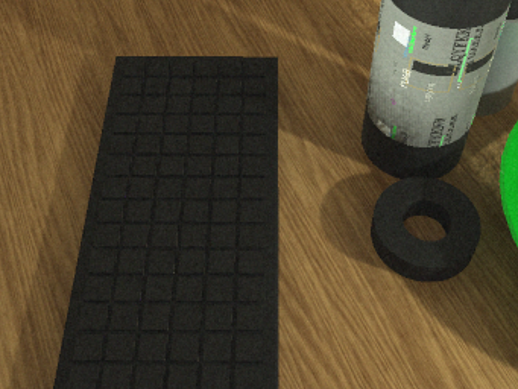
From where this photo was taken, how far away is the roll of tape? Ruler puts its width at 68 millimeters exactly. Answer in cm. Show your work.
True span ~ 6.8 cm, as given
Opposite edges: (374, 212), (475, 246)
Apparent span = sqrt((475 - 374)**2 + (246 - 212)**2) = 107 px
Focal length ~ 760 px
Depth = focal length * true span / apparent span = 760 * 6.8 / 107 = 48.3 cm
